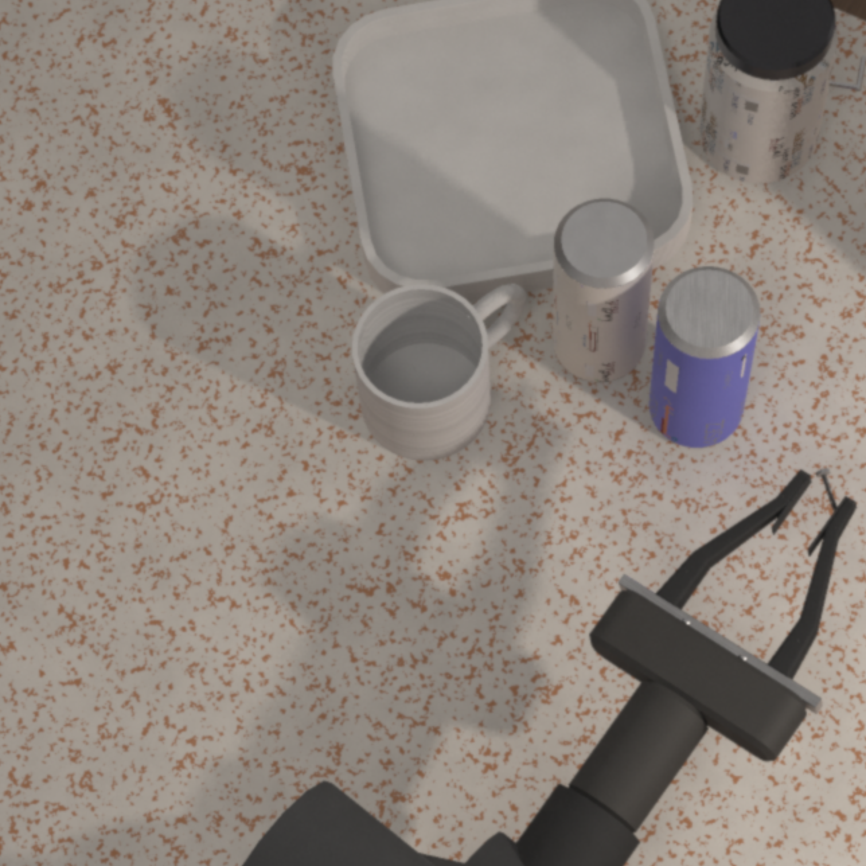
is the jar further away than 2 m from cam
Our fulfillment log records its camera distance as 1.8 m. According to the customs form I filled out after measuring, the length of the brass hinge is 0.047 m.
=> no
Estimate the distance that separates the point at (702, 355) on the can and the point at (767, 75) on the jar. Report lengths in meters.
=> about 0.2 m
